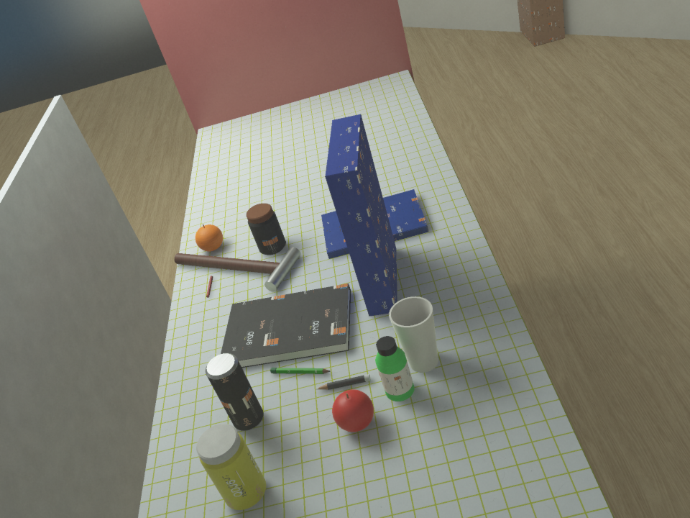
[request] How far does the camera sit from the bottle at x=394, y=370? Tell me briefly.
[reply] Estimated at 107.1 cm.
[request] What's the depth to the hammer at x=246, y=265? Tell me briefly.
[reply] Approximately 147.4 cm.
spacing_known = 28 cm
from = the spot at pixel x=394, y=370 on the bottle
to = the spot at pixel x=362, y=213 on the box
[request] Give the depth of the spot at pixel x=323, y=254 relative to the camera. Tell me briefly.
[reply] 159.6 cm from the camera.
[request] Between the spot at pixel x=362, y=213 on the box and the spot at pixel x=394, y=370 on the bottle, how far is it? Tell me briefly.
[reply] 28 cm
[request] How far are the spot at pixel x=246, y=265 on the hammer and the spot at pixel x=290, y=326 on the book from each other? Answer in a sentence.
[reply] It comes to 25.7 cm.
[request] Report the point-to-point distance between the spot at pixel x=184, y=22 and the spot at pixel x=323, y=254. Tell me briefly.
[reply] 96.9 cm
